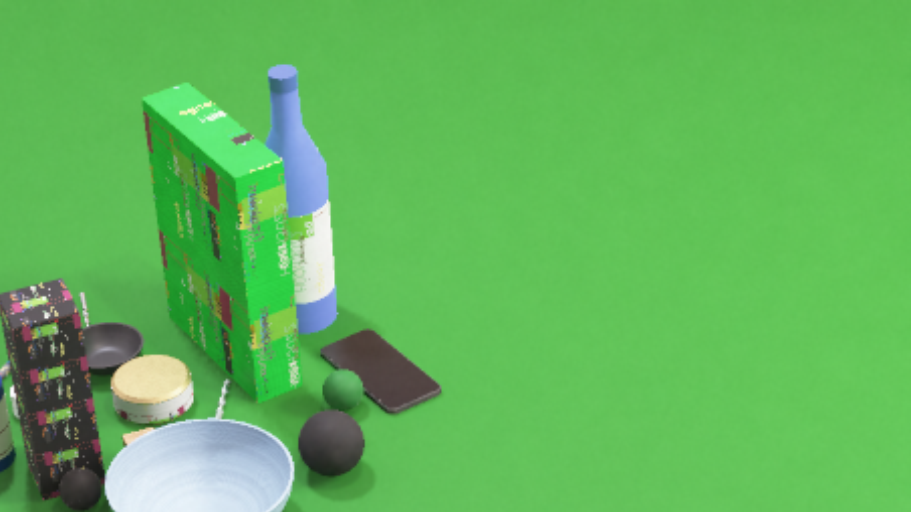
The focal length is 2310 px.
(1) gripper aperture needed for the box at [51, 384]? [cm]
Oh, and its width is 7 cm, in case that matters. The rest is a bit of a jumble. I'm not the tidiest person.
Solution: 7 cm
